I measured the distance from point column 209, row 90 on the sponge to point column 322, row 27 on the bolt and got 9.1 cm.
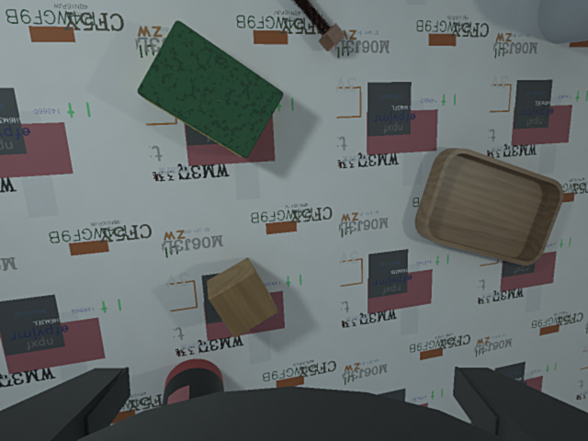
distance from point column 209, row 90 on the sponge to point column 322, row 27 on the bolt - 9.1 cm
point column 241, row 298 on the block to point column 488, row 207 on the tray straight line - 22.5 cm
